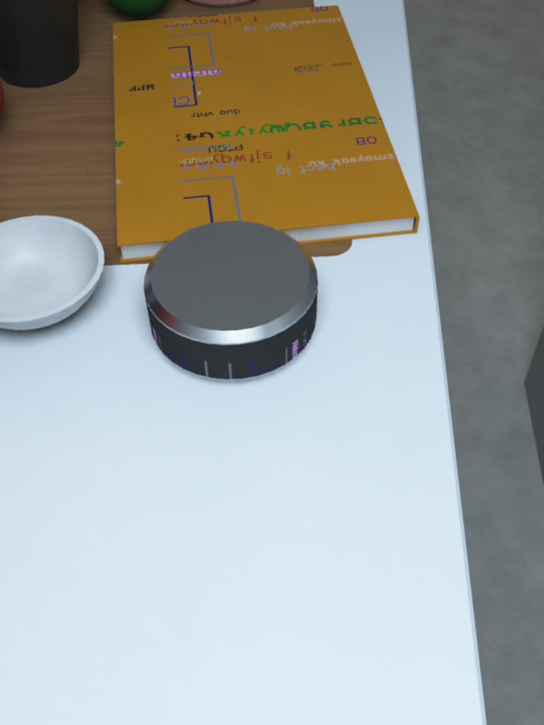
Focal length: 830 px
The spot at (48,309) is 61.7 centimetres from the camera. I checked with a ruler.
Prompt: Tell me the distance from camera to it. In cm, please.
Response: I'll go with the given 61.7 centimetres.

